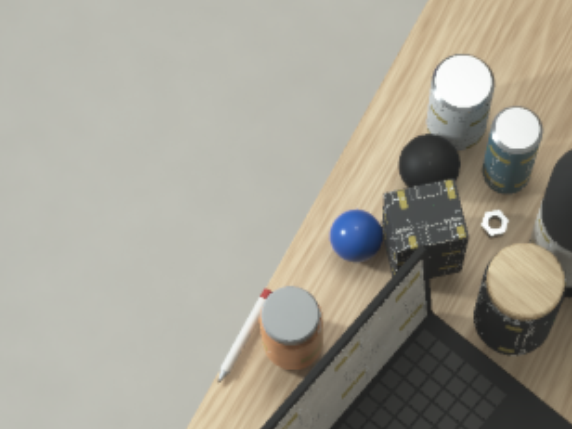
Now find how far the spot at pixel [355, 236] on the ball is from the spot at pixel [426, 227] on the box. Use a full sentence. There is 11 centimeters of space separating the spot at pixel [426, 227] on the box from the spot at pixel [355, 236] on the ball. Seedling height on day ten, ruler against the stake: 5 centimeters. The distance from the spot at pixel [426, 227] on the box to the spot at pixel [355, 236] on the ball is 11 centimeters.
